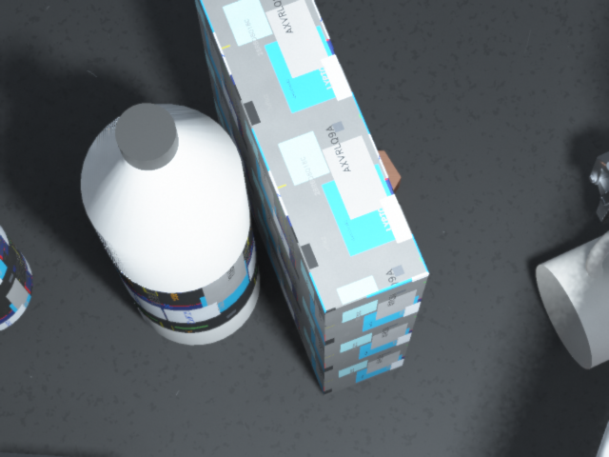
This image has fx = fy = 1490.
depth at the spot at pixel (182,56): 1.073 m
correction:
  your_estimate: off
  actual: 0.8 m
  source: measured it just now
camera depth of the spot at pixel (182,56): 0.8 m
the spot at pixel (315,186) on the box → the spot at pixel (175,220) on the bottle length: 0.056 m
